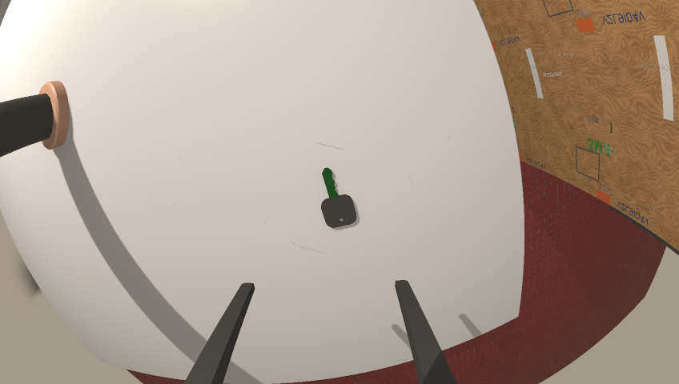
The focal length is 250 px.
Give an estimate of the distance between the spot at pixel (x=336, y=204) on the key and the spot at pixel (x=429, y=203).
Close to 7.7 centimeters.
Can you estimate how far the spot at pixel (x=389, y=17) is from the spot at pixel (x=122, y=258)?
Approximately 39.4 centimeters.
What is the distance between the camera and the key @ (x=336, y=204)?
Depth: 19.6 centimeters.
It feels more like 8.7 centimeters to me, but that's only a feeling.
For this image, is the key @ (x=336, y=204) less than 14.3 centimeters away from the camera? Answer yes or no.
No.
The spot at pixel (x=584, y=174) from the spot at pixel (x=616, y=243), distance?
Straight line: 225.5 centimeters.
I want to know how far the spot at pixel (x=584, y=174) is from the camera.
Roughly 37.2 centimeters.
